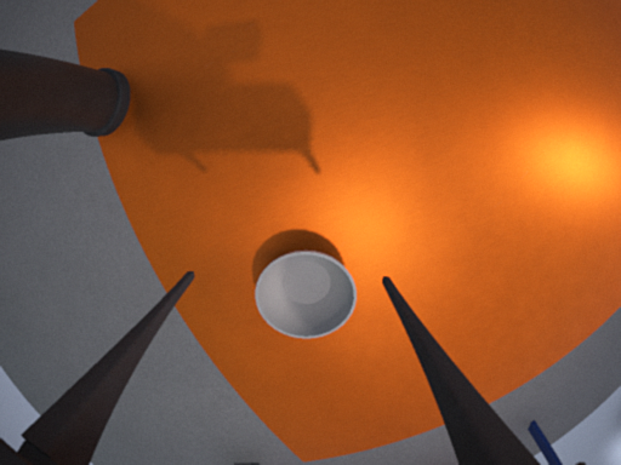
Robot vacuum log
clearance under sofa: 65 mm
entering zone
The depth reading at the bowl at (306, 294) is 323 mm.
